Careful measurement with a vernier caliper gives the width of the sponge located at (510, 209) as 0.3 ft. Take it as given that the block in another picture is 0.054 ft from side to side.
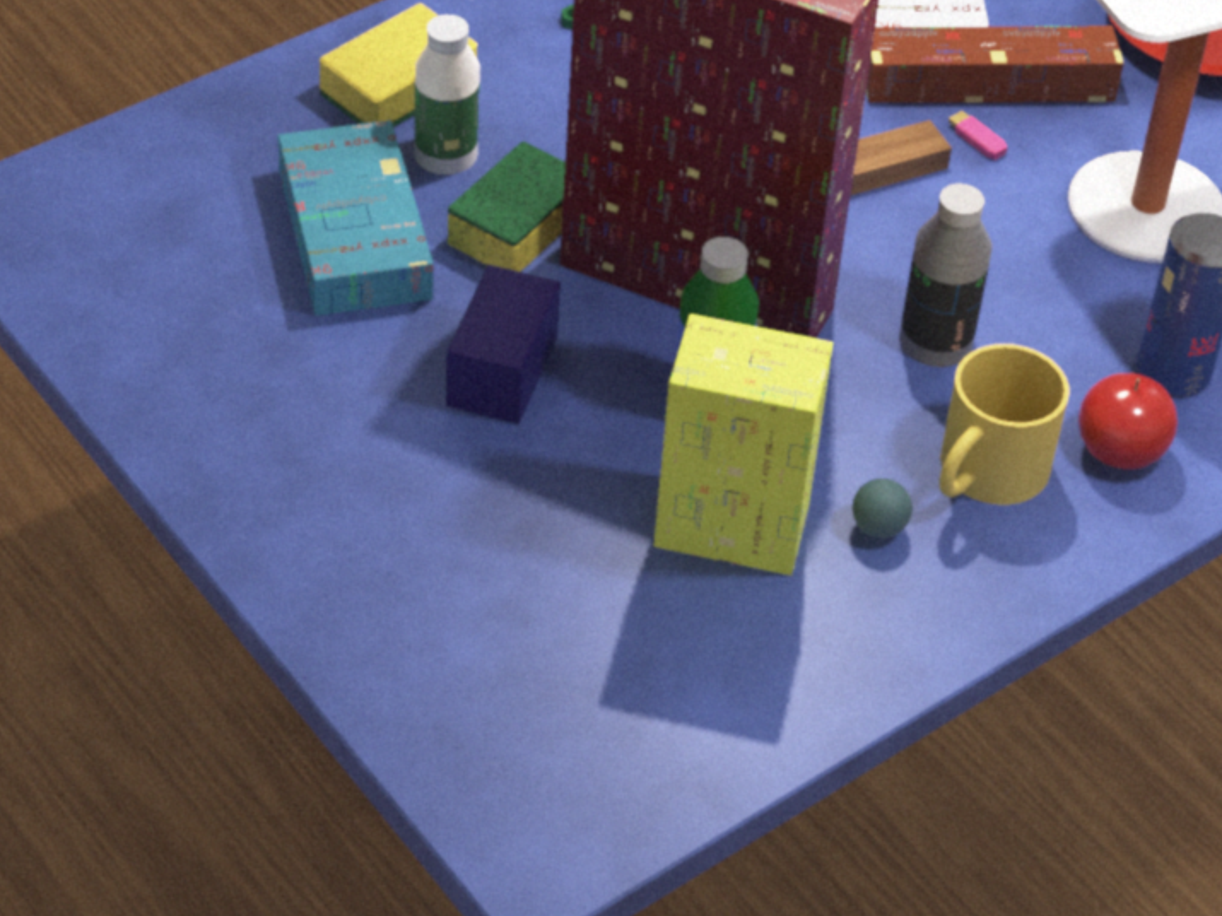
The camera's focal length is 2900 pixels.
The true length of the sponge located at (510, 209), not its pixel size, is 0.4 ft.
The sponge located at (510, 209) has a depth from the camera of 9.1 ft.
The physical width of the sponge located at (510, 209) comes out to 0.3 ft.
